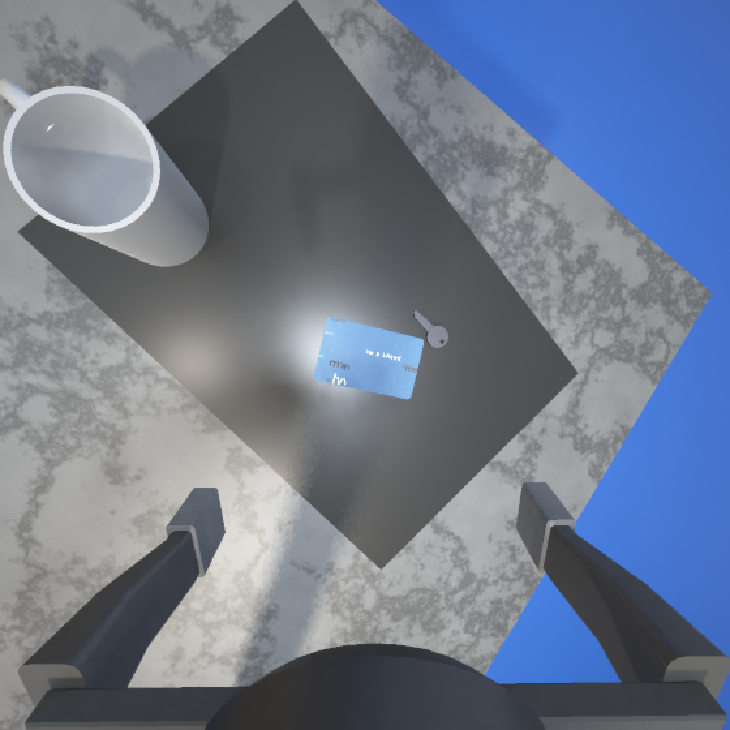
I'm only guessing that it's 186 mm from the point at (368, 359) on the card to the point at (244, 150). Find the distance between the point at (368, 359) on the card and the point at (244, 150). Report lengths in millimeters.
185
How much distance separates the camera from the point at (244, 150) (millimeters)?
266
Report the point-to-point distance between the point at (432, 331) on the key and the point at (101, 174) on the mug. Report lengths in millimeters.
256
